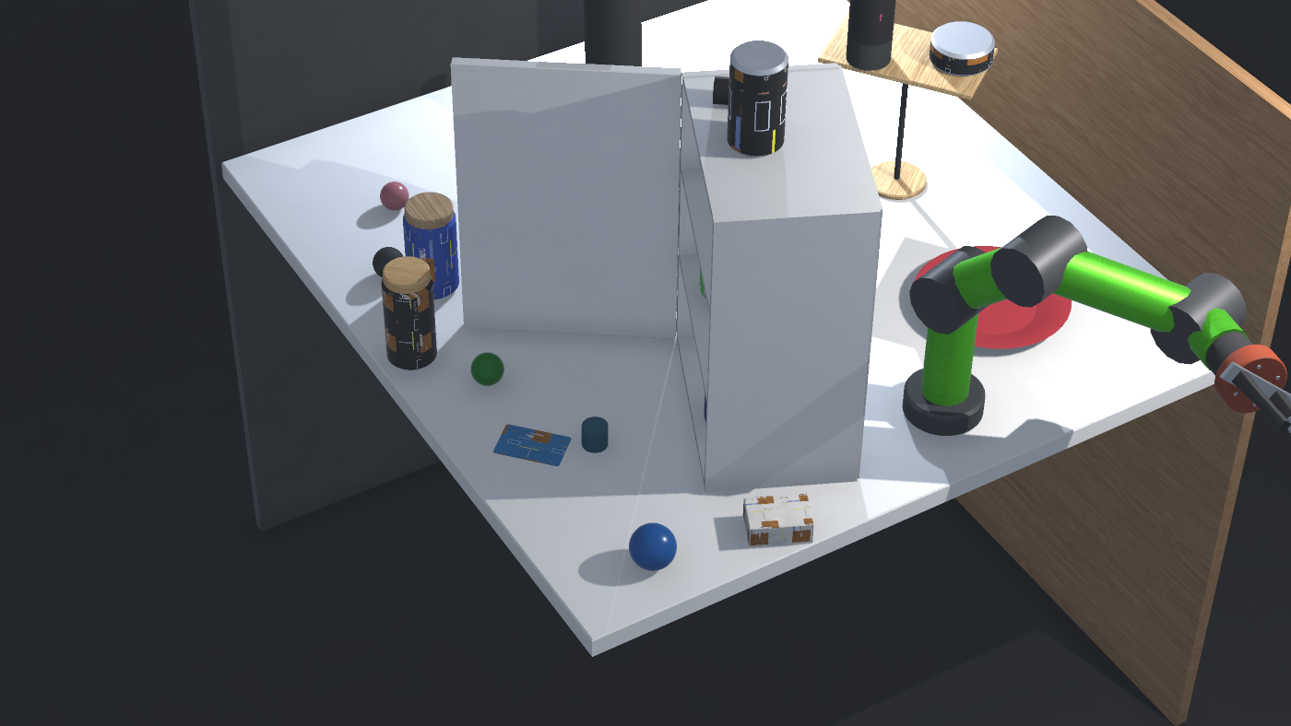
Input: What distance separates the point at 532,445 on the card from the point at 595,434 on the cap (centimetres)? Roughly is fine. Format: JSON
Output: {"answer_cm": 8}
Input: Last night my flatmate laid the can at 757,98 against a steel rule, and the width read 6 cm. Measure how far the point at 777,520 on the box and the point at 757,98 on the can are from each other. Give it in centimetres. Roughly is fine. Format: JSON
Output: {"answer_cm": 48}
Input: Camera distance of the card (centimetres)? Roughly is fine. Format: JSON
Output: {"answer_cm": 302}
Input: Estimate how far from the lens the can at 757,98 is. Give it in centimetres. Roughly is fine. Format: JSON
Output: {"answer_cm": 273}
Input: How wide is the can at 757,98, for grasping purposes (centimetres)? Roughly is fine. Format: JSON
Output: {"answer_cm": 6}
